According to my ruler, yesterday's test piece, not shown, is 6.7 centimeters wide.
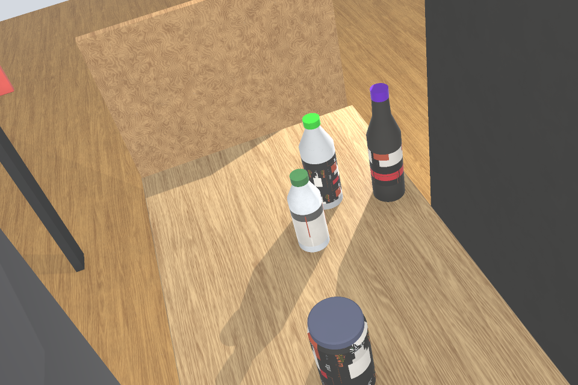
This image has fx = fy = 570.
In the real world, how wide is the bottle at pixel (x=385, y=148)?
Approximately 5.7 centimeters.

